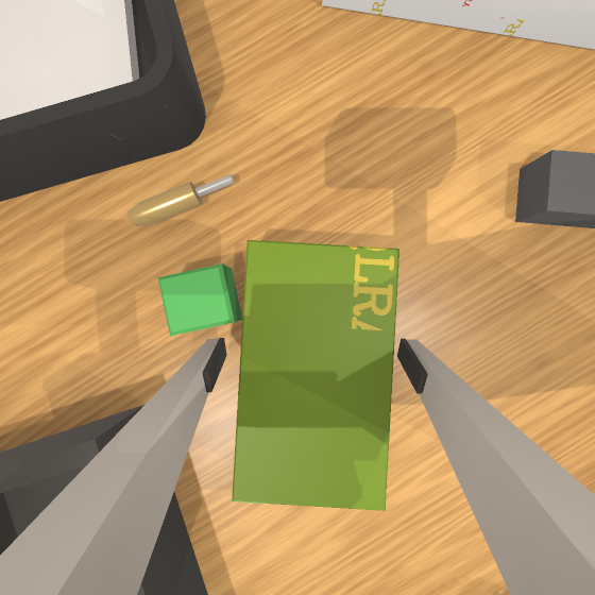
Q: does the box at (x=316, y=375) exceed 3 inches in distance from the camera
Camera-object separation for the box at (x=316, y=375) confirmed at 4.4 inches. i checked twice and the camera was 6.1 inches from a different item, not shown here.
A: Yes
